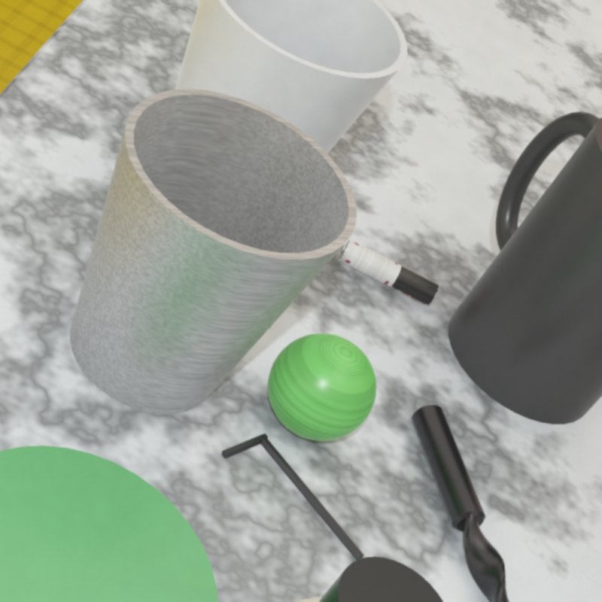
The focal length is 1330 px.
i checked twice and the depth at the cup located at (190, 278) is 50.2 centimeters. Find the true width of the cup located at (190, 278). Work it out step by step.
Distance from the camera ≈ 50.2 cm (from the question)
Edge pixels: (98, 229), (306, 286)
Apparent size = √((306 − 98)² + (286 − 229)²) = 216 px
Real size = distance from the camera × apparent size / focal length = 50.2 × 216 / 1330 = 8.2 cm
